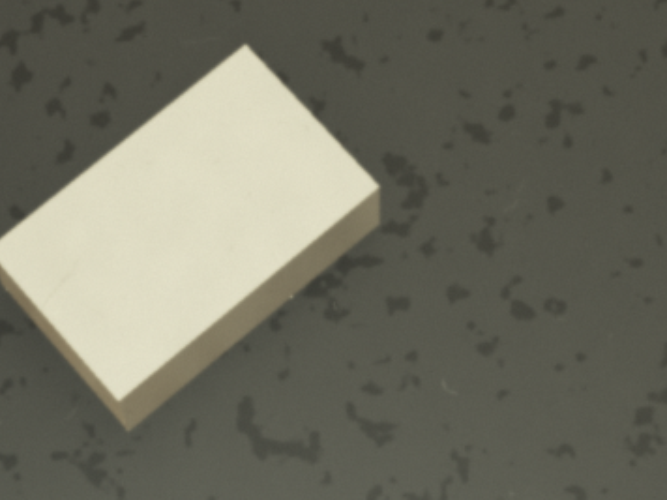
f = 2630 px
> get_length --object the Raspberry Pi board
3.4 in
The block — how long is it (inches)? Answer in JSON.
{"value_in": 3.4}
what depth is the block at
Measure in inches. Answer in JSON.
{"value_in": 26.1}
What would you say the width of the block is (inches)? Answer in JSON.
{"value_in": 2.3}
